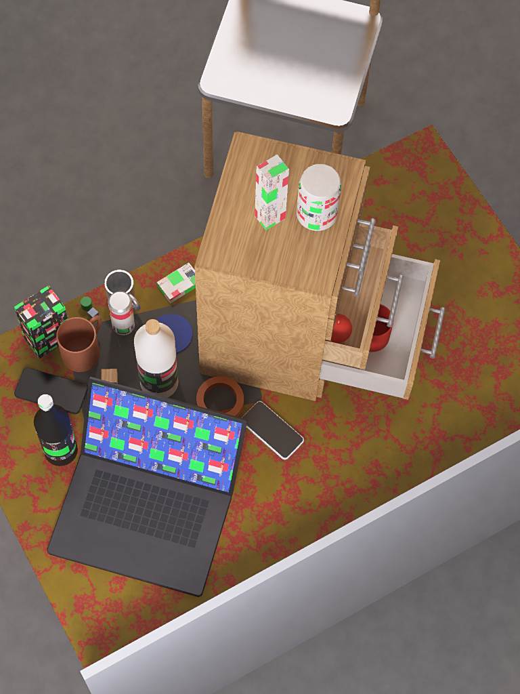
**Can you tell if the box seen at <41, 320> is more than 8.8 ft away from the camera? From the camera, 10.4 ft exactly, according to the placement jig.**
yes

